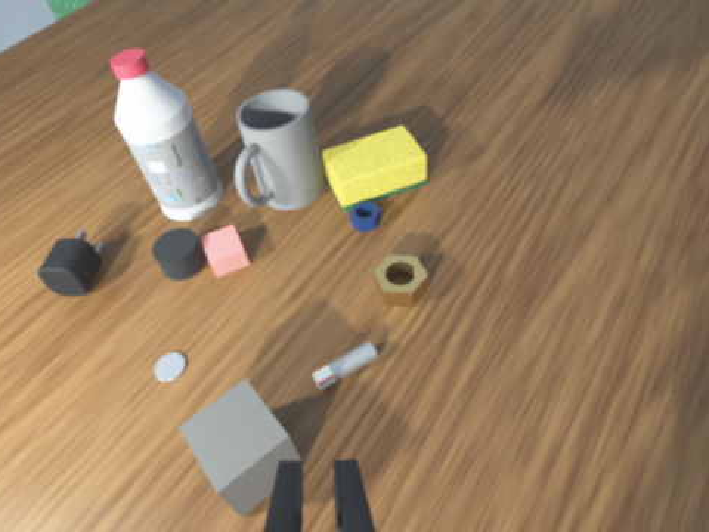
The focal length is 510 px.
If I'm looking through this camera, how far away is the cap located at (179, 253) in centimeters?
44.9 centimeters.
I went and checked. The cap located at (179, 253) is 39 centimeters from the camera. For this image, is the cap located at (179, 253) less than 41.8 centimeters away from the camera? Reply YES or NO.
YES.
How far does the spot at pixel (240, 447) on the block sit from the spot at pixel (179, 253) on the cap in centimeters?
18.3 centimeters.
